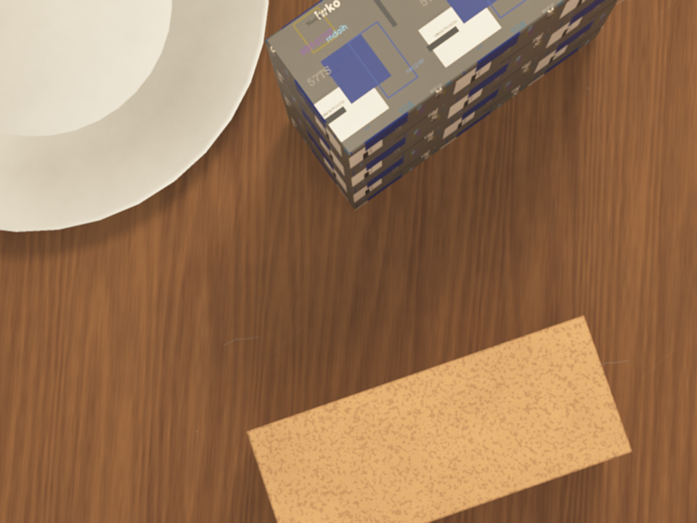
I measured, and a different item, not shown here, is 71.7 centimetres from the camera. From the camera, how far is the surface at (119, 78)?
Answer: Roughly 91.8 centimetres.
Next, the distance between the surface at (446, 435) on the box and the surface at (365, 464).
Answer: Roughly 4.3 centimetres.
